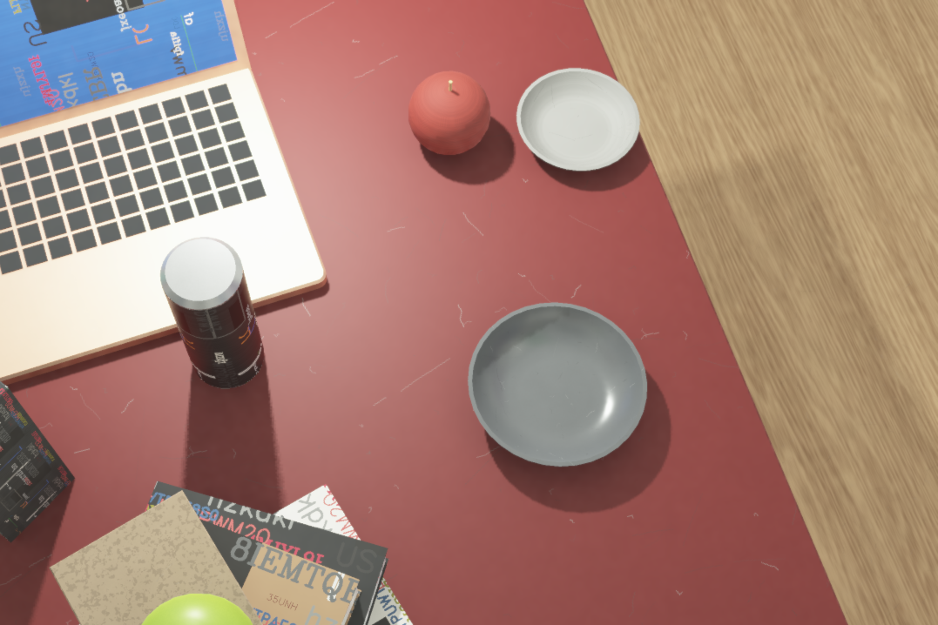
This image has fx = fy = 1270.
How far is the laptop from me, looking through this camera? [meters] Roughly 0.981m
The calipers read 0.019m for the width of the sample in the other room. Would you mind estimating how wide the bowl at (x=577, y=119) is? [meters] Roughly 0.096m
